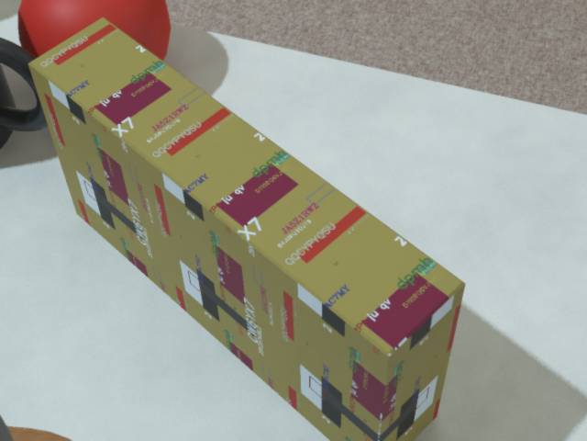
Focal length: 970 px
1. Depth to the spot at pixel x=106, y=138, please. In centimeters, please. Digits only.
34
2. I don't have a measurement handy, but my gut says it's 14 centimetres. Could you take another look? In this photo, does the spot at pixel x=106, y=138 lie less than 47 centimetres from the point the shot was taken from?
yes
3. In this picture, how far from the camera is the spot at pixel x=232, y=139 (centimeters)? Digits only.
33
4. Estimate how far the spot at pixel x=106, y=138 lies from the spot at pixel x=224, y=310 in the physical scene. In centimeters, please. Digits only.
8
